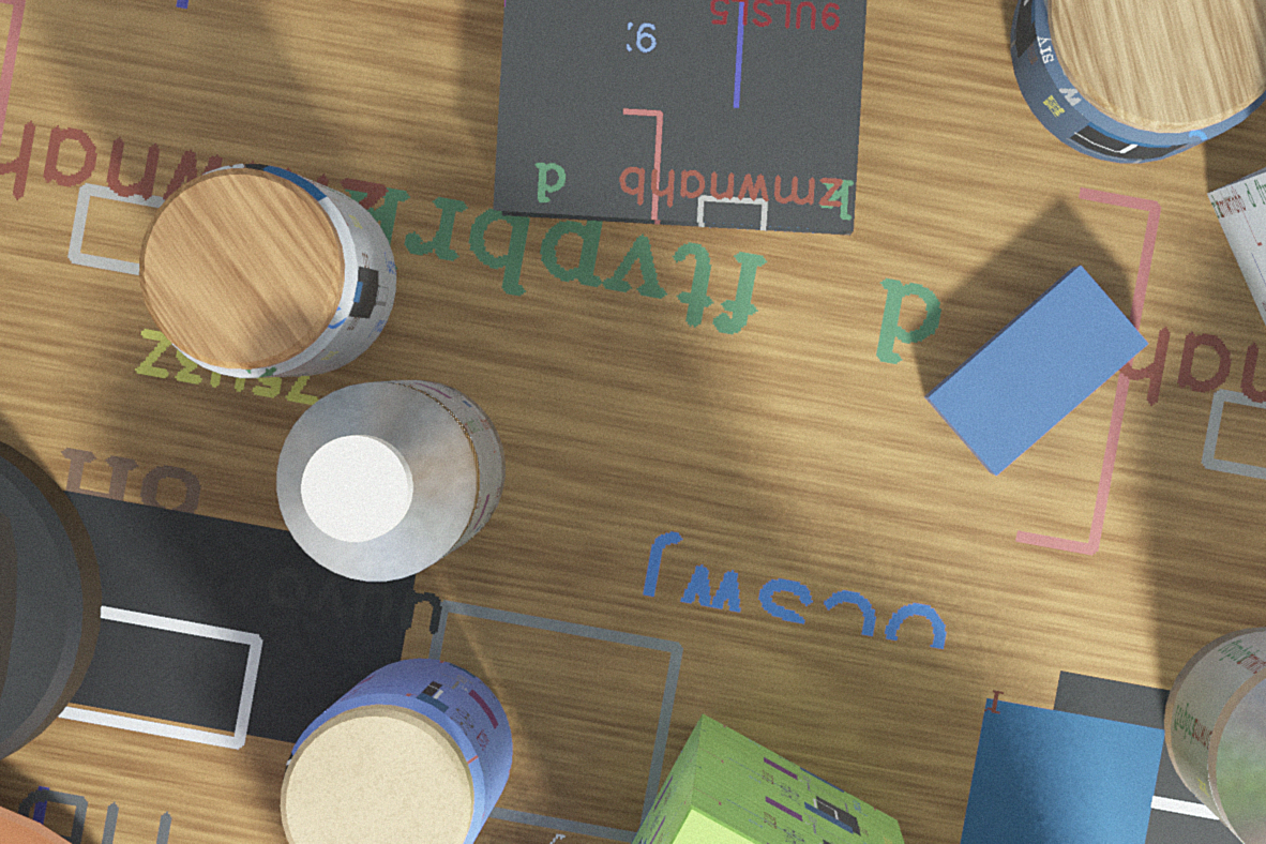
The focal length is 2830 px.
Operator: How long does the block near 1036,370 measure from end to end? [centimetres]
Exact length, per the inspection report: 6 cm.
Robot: 6
